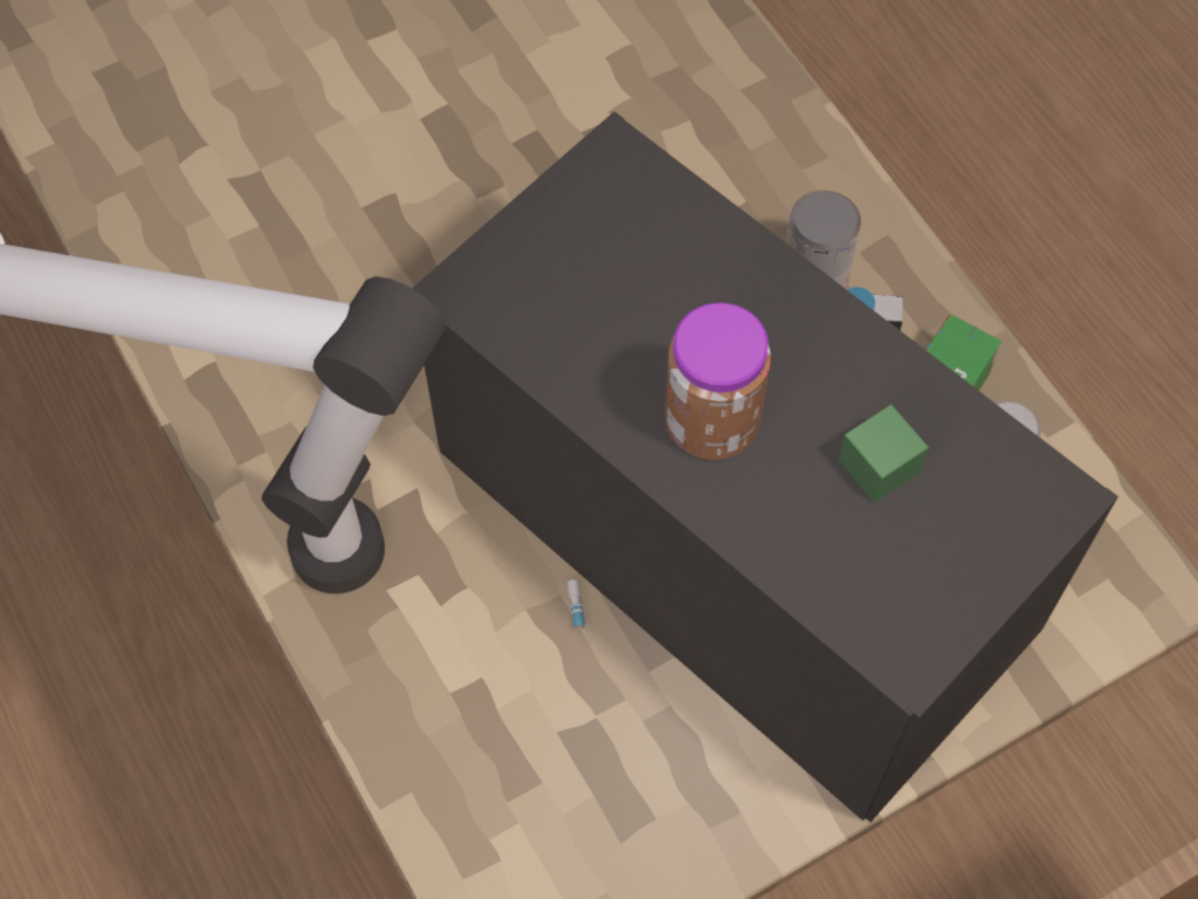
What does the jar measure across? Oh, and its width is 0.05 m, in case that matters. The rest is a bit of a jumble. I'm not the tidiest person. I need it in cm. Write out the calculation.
True span ≈ 5.0 cm (from the question)
So the width is 5.0 cm.
